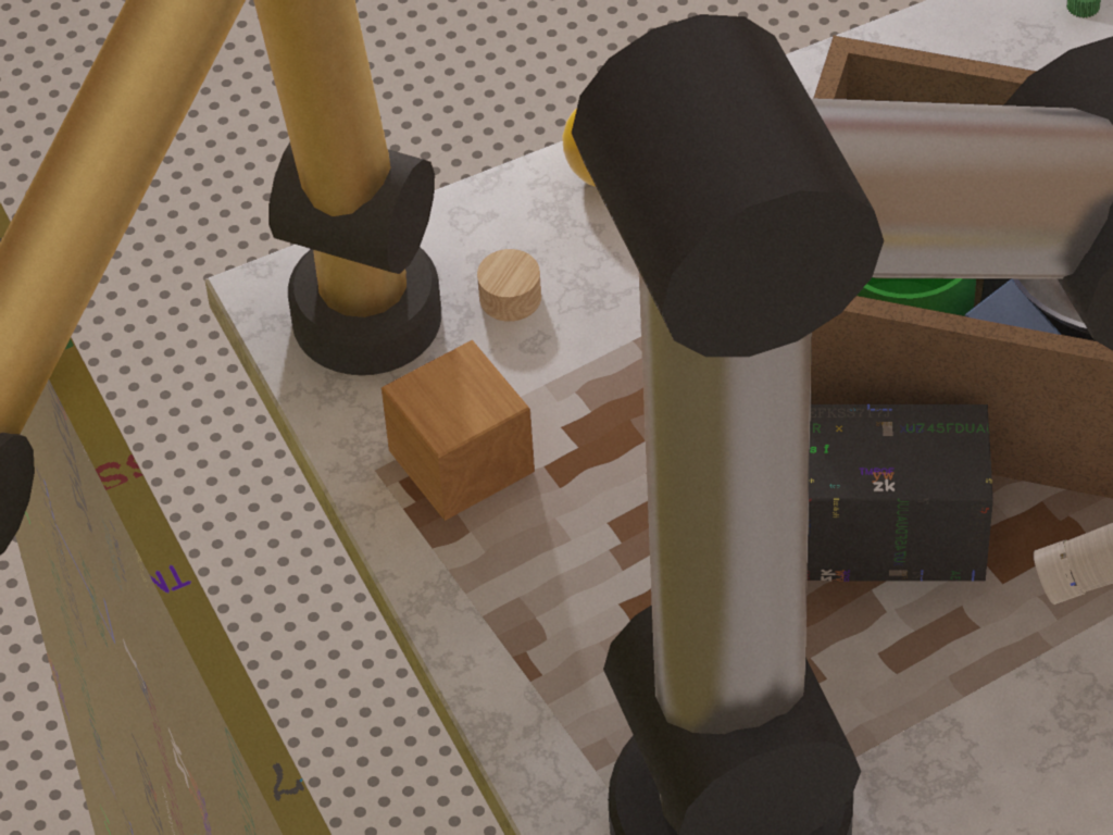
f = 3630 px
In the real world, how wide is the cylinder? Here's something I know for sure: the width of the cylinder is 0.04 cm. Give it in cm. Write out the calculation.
0.04 cm can't be right, so I'll go by the picture.
Distance ≈ 212.5 cm
Opposite edges: (478, 285), (540, 285)
Apparent span = 540 − 478 = 62 px
Actual span = distance × apparent span ÷ focal length = 212.5 × 62 ÷ 3630 = 3.6 cm
